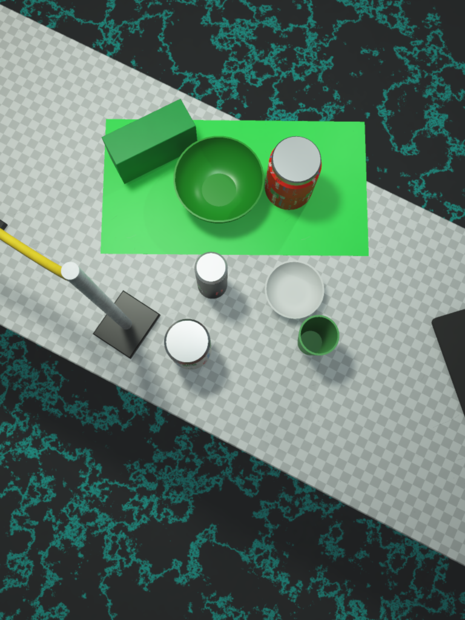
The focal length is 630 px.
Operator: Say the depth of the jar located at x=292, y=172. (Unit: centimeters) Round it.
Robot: 102 centimeters
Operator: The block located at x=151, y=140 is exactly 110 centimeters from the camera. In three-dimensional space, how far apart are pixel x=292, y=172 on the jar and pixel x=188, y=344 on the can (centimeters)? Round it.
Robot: 33 centimeters
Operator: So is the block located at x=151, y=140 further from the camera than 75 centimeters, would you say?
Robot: yes
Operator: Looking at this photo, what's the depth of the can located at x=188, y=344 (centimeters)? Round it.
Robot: 102 centimeters
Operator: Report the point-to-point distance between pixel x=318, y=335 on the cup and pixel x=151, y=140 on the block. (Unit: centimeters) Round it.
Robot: 46 centimeters
